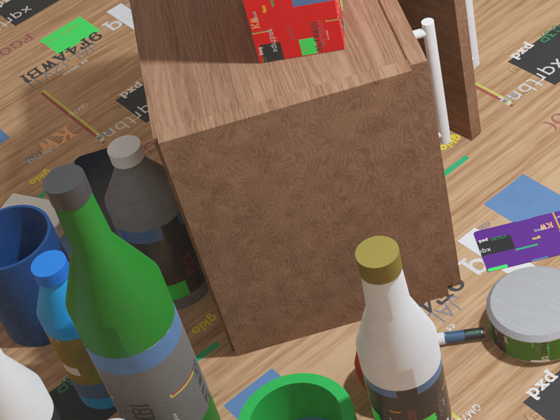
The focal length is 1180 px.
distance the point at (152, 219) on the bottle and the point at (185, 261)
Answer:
6.6 cm.
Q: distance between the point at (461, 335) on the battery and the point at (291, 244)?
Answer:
17 cm.
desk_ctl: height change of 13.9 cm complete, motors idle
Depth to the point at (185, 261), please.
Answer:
108.6 cm.
